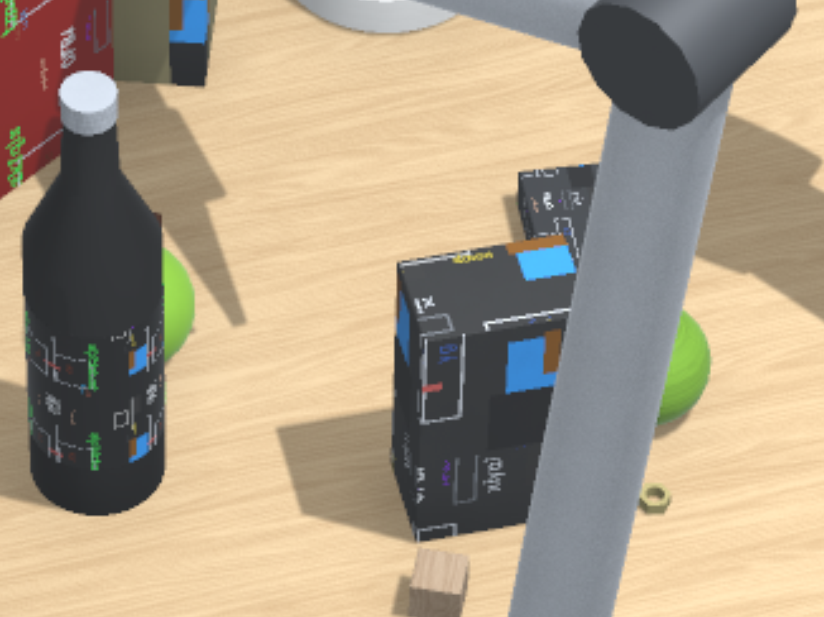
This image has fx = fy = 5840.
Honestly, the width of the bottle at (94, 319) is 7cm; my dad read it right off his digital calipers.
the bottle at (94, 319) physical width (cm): 7
